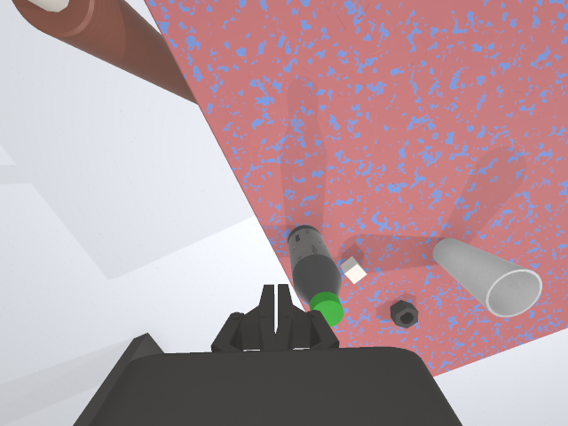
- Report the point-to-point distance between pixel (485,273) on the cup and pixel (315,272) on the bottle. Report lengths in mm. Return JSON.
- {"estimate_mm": 220}
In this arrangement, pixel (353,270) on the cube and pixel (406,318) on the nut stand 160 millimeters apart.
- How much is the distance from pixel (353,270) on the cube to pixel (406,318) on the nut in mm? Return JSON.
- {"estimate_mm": 160}
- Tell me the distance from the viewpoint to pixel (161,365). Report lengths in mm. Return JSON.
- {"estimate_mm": 88}
